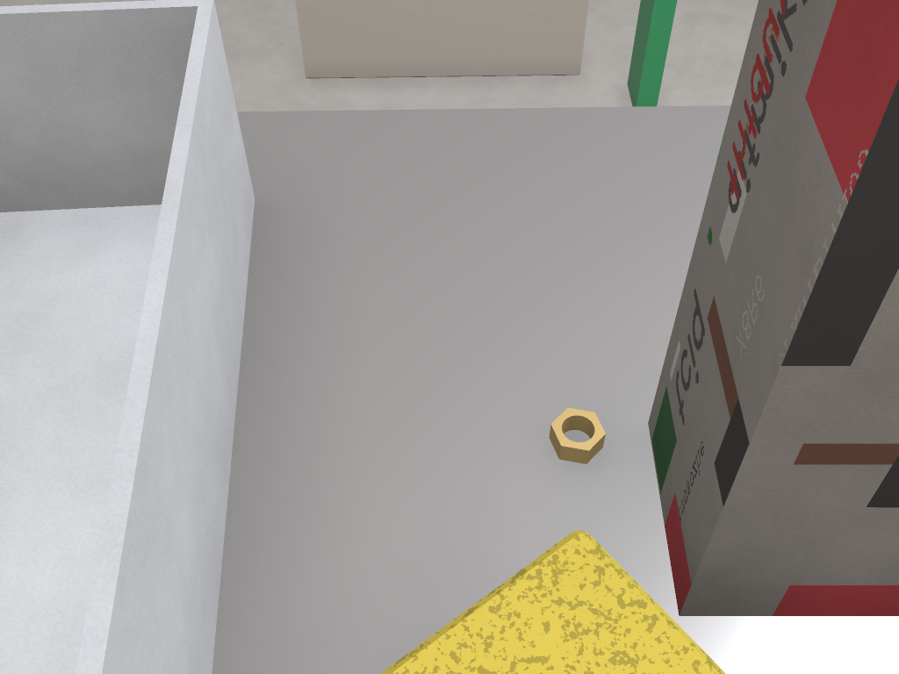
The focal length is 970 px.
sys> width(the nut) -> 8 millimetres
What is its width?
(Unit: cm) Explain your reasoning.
True span ~ 0.8 cm (given)
There's nothing to calculate: the width is 0.8 cm.
